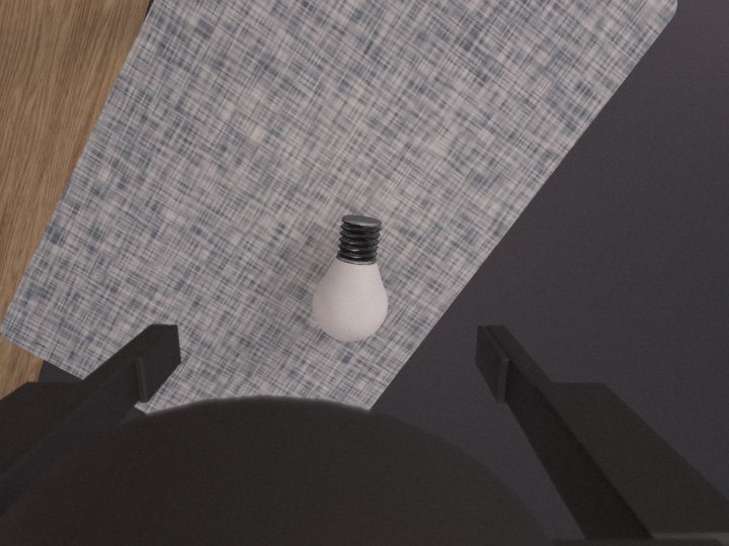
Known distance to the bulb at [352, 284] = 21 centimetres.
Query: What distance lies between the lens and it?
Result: 21 centimetres
